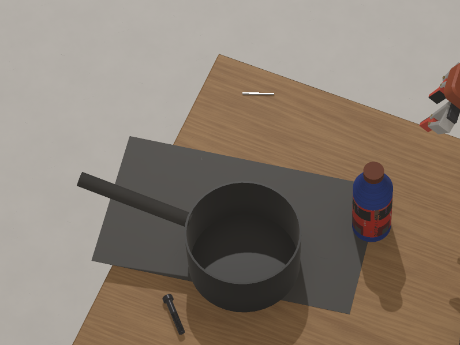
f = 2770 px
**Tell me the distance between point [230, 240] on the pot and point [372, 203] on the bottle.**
0.8 feet

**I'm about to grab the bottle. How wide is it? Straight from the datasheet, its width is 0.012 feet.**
0.012 feet can't be right. It looks like about 0.2 feet.

